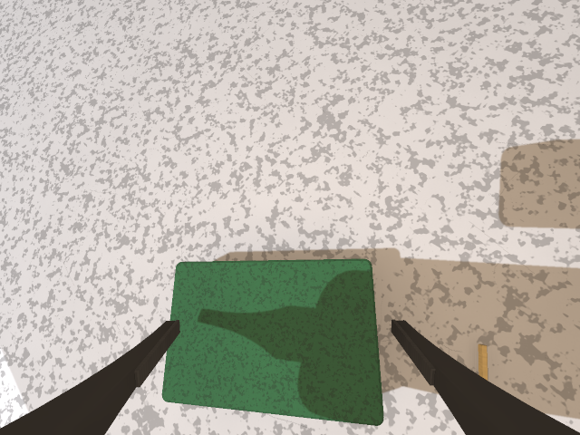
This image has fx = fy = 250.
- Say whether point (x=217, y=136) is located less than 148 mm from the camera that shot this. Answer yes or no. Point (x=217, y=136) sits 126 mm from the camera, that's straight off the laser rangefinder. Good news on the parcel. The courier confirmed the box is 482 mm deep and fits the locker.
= Yes
